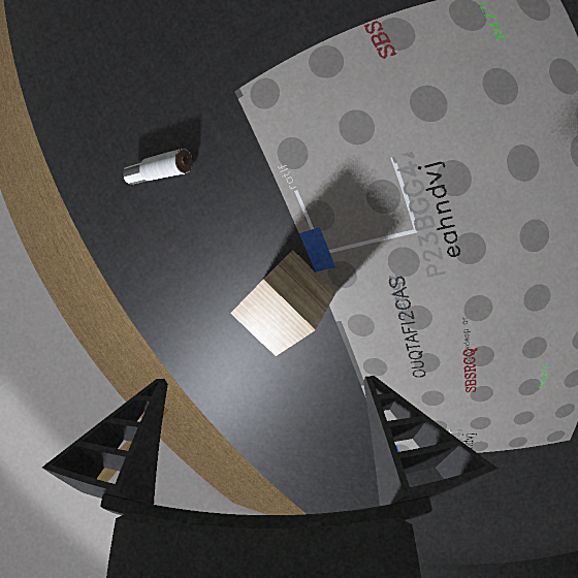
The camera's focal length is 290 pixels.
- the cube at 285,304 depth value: 167 millimeters
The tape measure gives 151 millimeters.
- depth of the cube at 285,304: 151 millimeters
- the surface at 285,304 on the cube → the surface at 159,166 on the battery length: 120 millimeters
